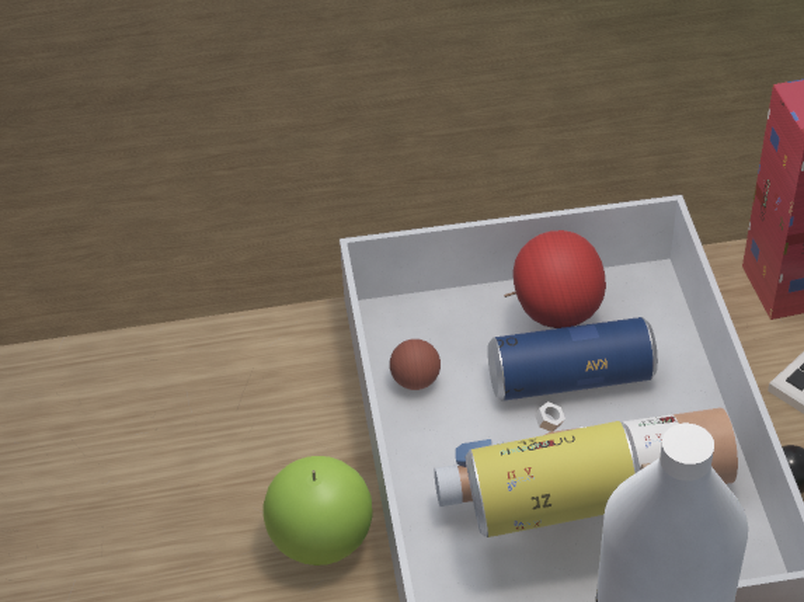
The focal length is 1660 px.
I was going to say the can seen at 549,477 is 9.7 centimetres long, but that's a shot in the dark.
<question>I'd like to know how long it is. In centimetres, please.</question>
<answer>about 12.3 centimetres</answer>
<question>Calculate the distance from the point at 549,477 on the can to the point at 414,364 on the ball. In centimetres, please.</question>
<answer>about 20.6 centimetres</answer>
